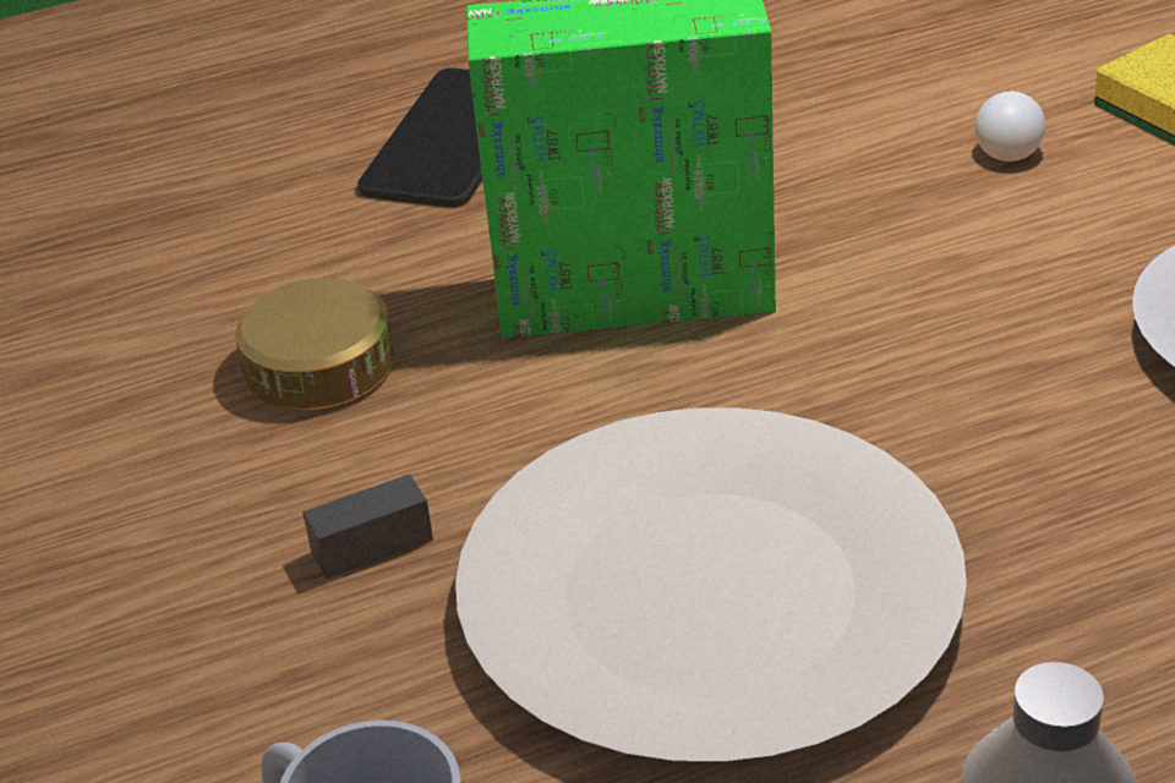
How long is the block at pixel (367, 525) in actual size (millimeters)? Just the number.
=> 61
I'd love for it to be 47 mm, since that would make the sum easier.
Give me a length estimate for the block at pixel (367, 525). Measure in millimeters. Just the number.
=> 61
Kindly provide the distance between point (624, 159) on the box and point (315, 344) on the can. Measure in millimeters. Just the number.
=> 196
